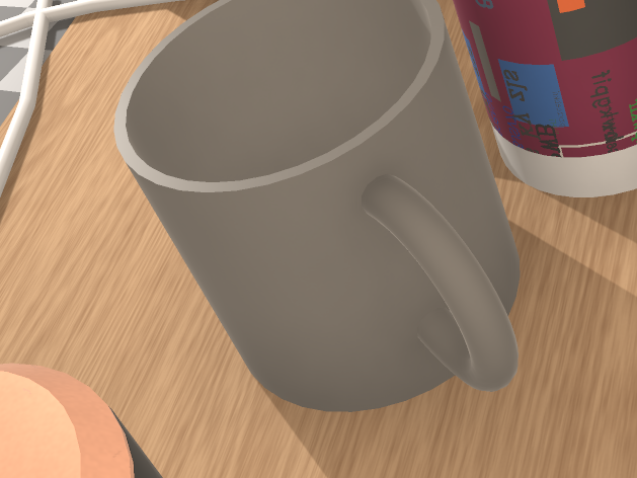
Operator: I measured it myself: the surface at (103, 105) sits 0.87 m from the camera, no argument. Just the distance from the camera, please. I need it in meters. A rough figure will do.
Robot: 0.87 m.
